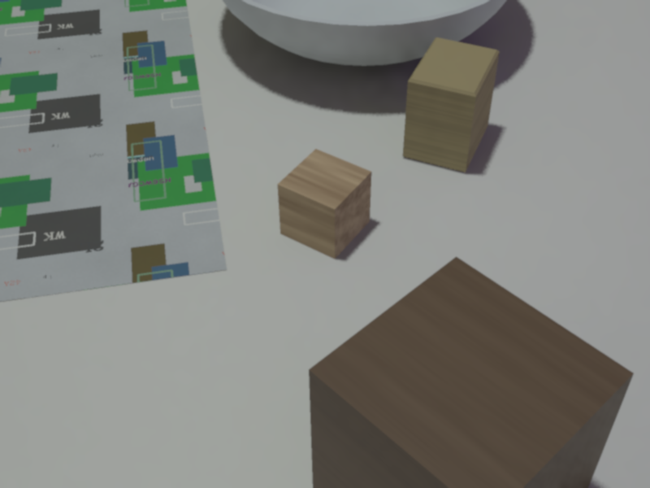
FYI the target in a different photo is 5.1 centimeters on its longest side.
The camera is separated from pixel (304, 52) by 39 centimeters.
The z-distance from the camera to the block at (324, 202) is 31 centimeters.
